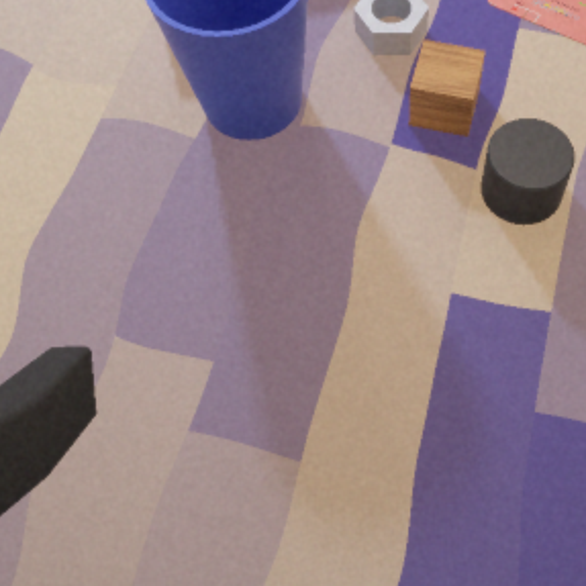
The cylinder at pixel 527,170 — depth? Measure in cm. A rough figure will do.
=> about 43 centimeters
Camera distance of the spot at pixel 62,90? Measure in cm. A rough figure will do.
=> about 53 centimeters
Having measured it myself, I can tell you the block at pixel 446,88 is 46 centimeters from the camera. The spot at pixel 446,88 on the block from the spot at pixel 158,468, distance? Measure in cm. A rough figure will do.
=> about 24 centimeters
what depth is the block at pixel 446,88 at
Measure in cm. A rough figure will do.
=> 46 centimeters
